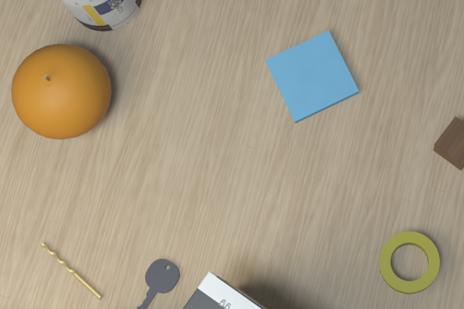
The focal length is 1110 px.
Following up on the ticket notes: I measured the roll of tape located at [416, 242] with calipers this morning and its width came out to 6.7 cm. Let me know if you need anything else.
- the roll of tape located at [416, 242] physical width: 6.7 cm
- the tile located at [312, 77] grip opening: 8.3 cm
